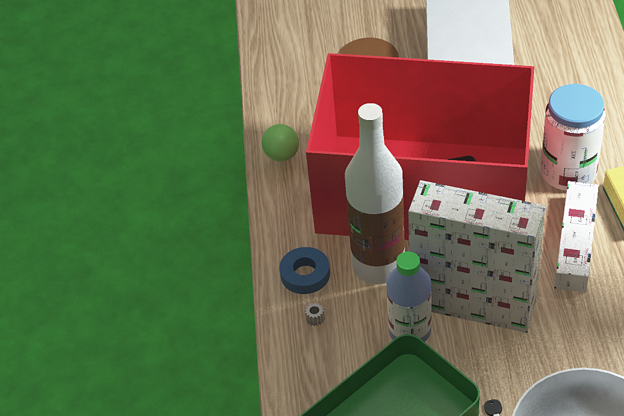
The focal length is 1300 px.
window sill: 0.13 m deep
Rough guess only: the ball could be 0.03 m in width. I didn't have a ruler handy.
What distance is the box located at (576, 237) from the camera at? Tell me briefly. Looks like 1.83 m.
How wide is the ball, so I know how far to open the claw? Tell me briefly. Roughly 0.06 m.
